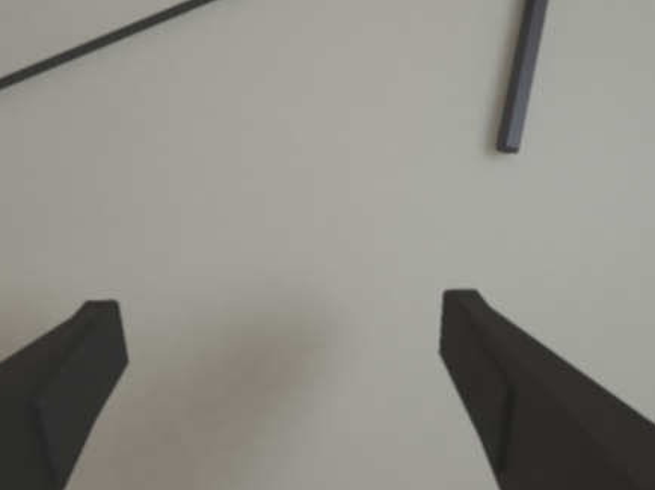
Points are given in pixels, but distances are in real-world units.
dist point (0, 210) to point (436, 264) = 0.163 metres.
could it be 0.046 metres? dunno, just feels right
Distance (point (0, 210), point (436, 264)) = 0.163 metres.
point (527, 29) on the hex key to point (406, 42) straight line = 0.046 metres.
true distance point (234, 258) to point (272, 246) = 0.015 metres.
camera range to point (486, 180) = 0.184 metres.
